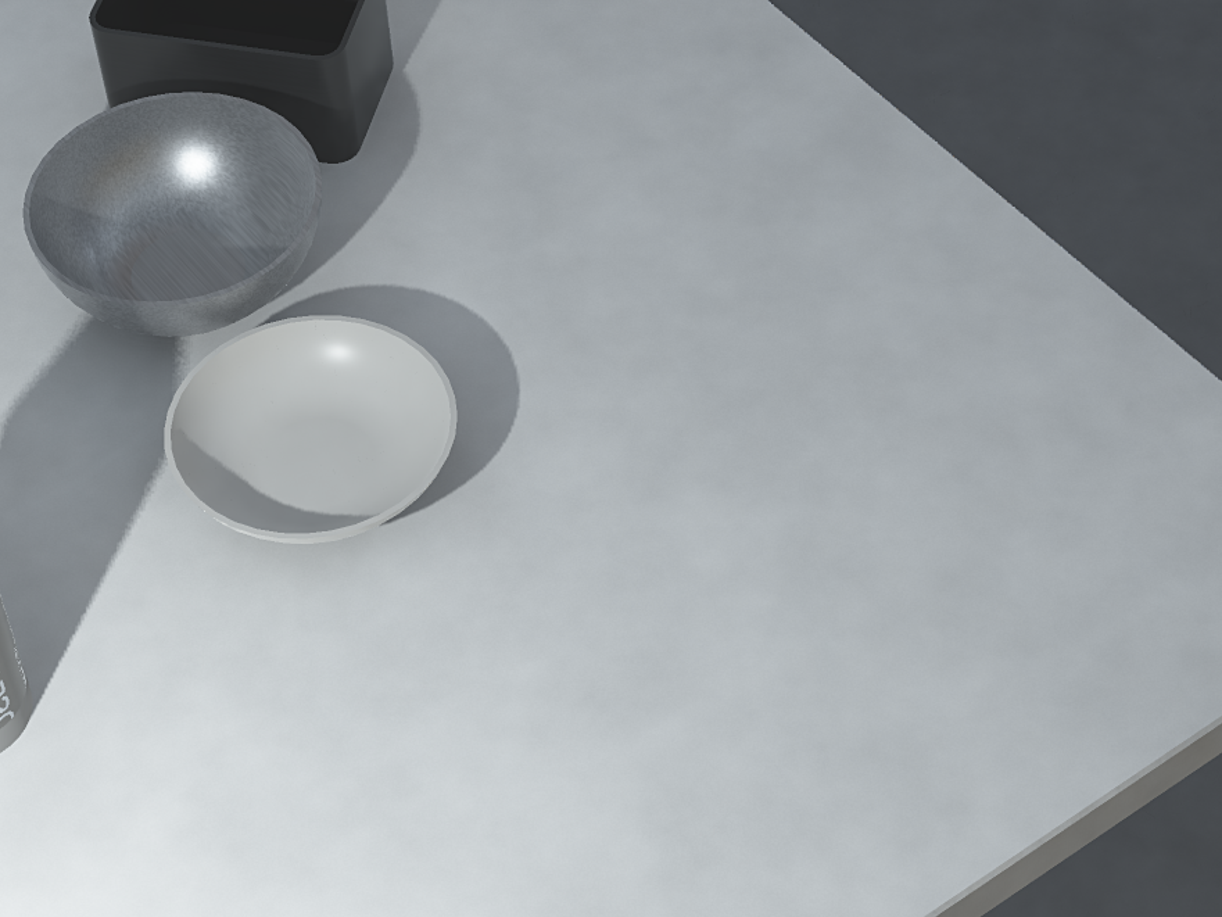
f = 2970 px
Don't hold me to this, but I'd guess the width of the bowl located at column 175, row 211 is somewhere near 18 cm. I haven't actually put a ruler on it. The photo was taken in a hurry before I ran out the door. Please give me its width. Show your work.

Depth ≈ 142.8 cm
Opposite edges: (22, 214), (319, 214)
Size in pixels = 319 - 22 = 297 px
Physical size = depth * size in pixels / focal length = 142.8 * 297 / 2970 = 14.3 cm
